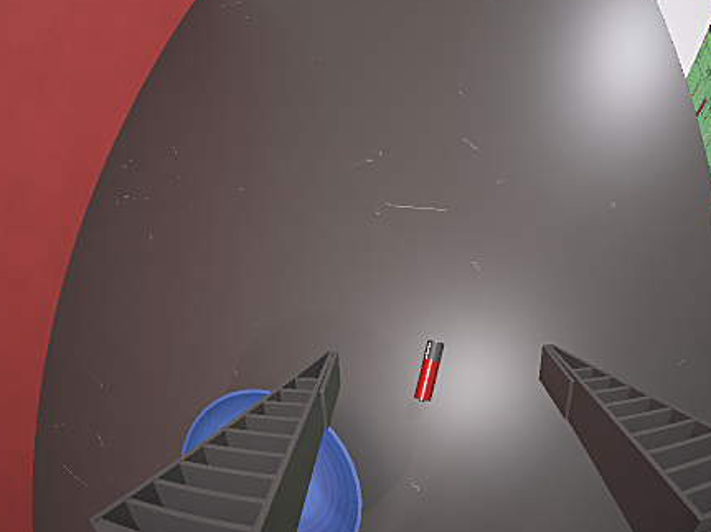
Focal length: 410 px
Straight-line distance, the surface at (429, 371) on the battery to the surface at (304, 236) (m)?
About 0.183m apart.
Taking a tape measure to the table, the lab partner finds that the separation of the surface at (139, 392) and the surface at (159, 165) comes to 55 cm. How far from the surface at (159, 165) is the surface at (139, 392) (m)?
Straight line: 0.55m.
